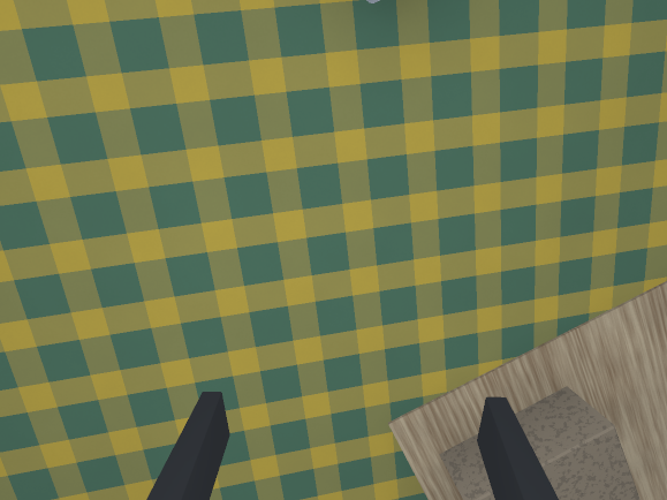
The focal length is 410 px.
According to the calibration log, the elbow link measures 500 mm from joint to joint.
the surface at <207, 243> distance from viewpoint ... 174 mm
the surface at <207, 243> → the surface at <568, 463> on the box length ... 187 mm
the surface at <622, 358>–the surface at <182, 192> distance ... 232 mm
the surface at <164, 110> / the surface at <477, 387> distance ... 191 mm
